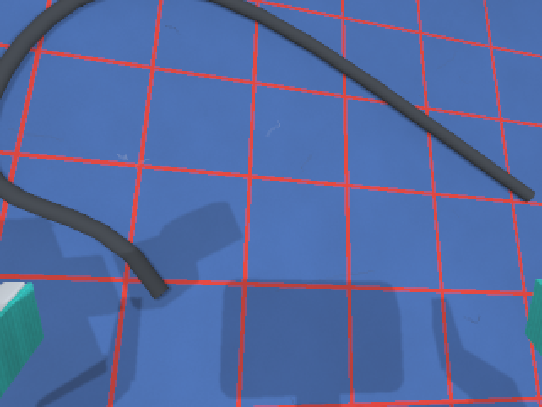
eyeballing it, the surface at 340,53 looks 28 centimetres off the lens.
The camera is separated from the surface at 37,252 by 17.4 centimetres.
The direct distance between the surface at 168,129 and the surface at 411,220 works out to 11.8 centimetres.
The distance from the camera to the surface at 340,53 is 22.4 centimetres.
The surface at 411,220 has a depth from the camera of 21.3 centimetres.
